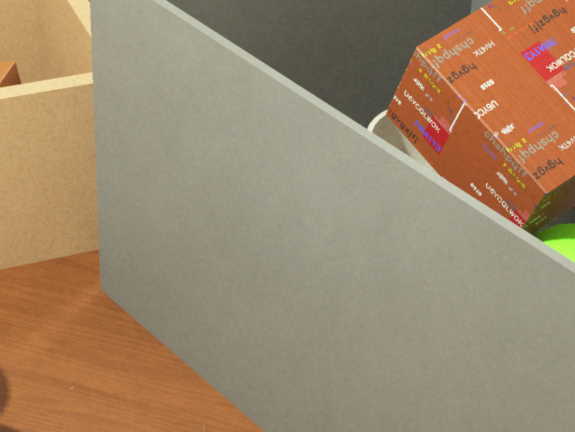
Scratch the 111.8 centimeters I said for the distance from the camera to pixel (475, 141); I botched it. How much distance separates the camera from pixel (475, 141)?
80.3 centimeters.
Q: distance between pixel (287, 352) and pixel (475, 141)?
14.6 centimeters.
